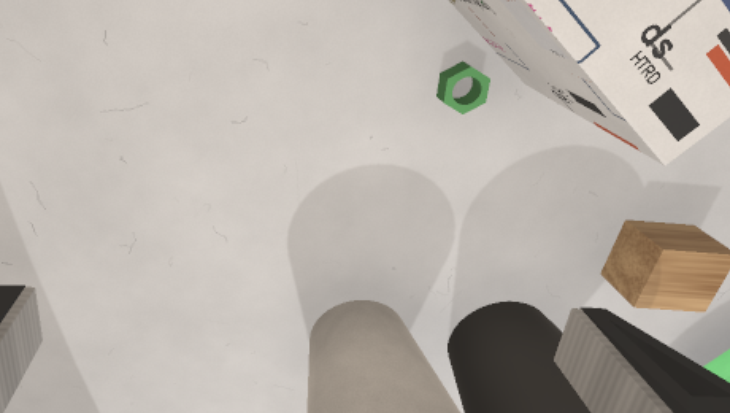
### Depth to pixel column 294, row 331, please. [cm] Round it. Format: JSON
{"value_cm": 31}

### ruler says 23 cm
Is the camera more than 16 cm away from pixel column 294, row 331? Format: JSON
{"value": true}

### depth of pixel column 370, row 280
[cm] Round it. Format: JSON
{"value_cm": 22}

